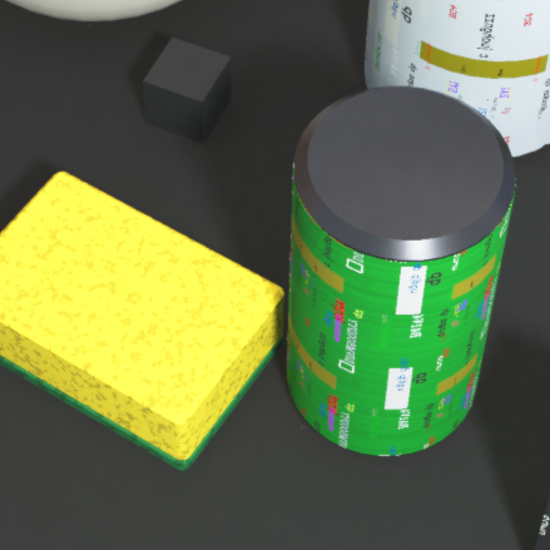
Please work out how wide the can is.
Roughly 6.4 centimetres

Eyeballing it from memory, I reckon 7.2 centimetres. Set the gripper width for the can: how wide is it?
Roughly 6.4 centimetres

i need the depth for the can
Roughly 49 centimetres

